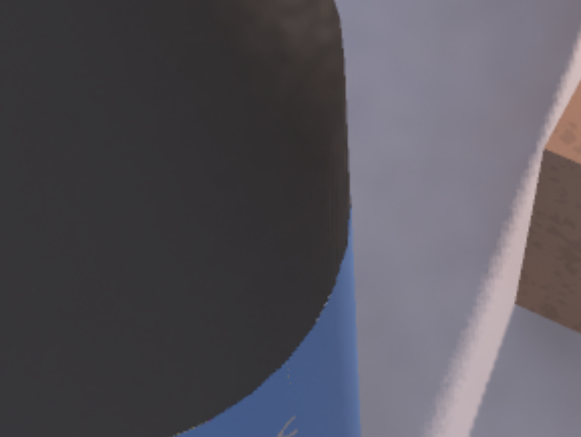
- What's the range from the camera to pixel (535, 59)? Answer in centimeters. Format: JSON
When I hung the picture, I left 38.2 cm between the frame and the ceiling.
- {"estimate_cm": 40.3}
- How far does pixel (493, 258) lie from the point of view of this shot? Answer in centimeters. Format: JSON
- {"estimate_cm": 37.5}
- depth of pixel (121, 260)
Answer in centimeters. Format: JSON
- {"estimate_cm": 16.1}
